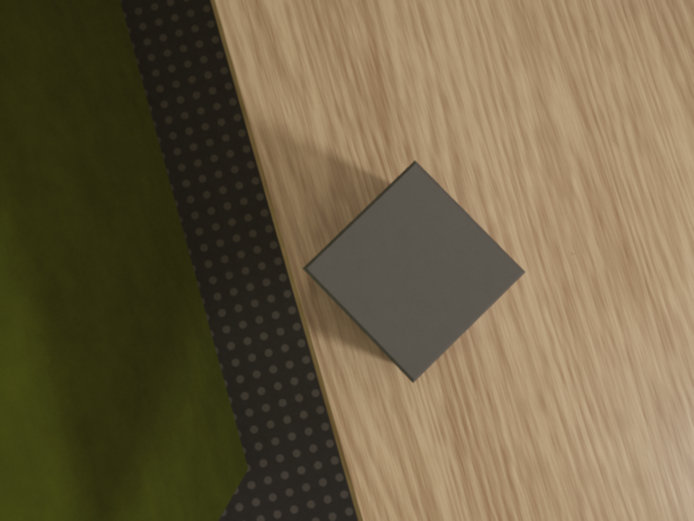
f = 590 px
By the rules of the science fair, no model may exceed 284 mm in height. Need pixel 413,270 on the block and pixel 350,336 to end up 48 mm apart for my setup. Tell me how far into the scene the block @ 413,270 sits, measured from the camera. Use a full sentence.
Measured from the camera, the block @ 413,270 is 191 mm away.
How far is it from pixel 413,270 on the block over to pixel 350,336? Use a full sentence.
The direct distance between pixel 413,270 on the block and pixel 350,336 works out to 60 mm.
